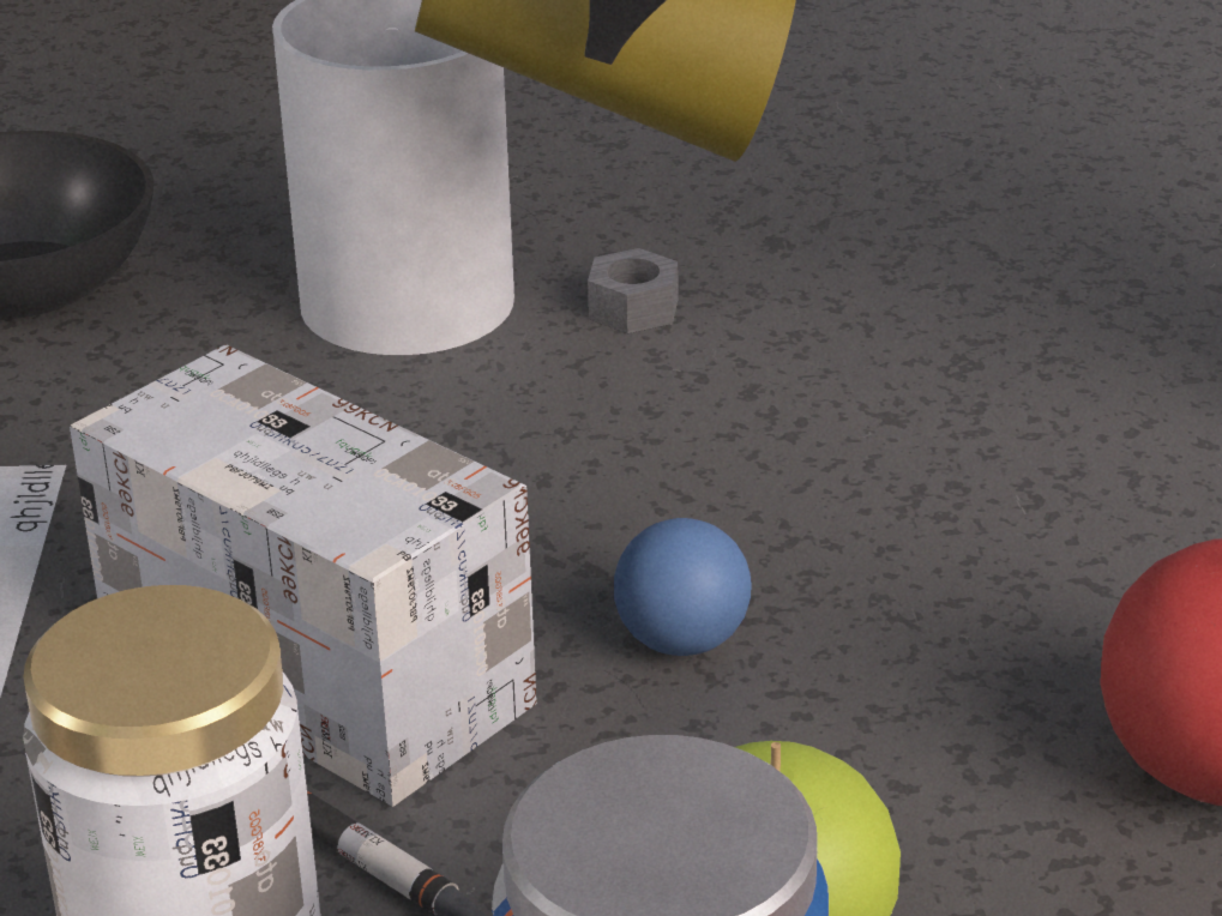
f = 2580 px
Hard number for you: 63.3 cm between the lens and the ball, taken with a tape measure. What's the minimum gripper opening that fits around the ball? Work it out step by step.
Distance from the camera ≈ 63.3 cm, as given
Edge pixels: (614, 586), (750, 586)
Span in the image = 750 - 614 = 136 px
Real span = distance from the camera × span in the image / focal length = 63.3 × 136 / 2580 = 3.3 cm
